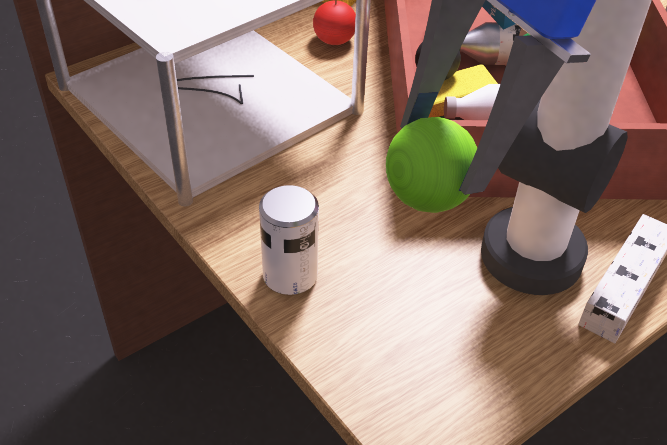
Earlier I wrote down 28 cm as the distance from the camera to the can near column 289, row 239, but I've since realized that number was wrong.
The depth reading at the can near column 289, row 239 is 88 cm.
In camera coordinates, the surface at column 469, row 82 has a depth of 117 cm.
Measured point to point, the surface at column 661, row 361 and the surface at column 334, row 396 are 122.1 cm apart.
